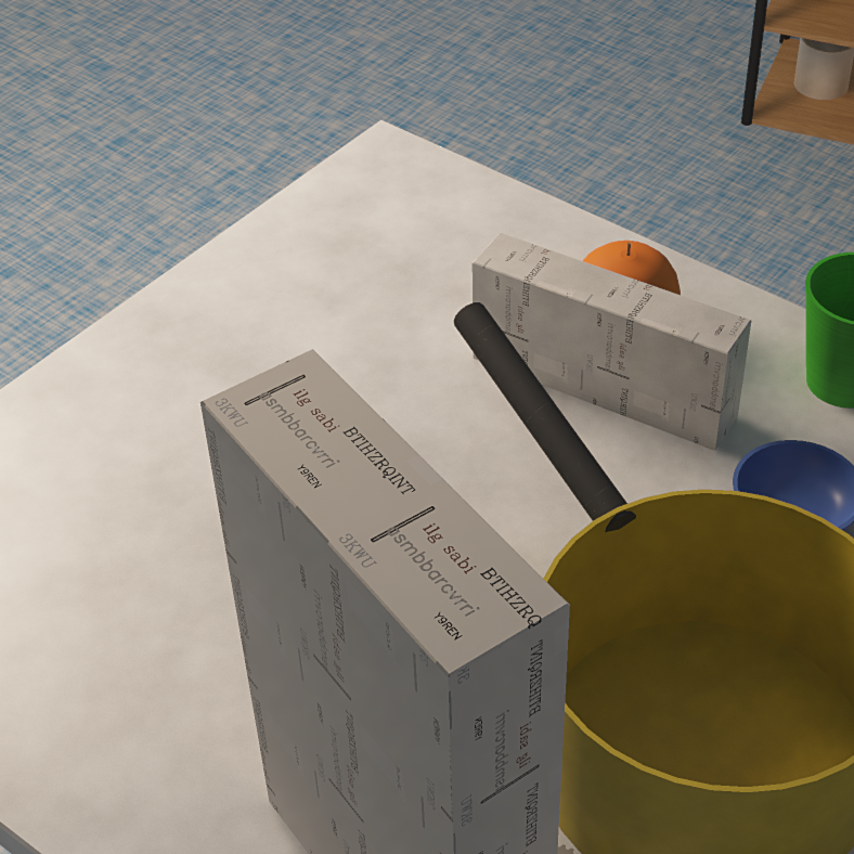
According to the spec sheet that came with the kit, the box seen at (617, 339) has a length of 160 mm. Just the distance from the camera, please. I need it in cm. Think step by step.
Physical size = 16.0 cm, as given
Edge pixels: (473, 294), (741, 388)
Apparent size = √((741 − 473)² + (388 − 294)²) = 284 px
Focal length ≈ 1650 px
Depth = focal length × physical size / apparent size = 1650 × 16.0 / 284 = 93.0 cm
